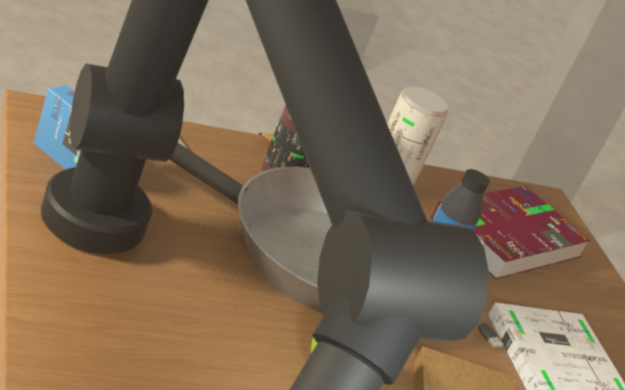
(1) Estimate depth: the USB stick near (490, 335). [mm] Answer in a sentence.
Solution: Relative to the camera, the USB stick near (490, 335) sits at a depth of 1255 mm.
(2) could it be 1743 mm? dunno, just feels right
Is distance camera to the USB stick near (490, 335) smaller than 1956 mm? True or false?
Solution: True.
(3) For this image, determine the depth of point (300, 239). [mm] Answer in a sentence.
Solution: The camera is separated from point (300, 239) by 1289 mm.
